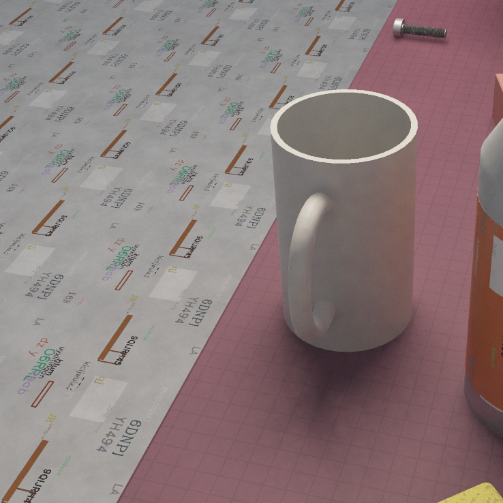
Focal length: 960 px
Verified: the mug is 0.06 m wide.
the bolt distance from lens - 0.71 m.
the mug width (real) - 0.06 m.
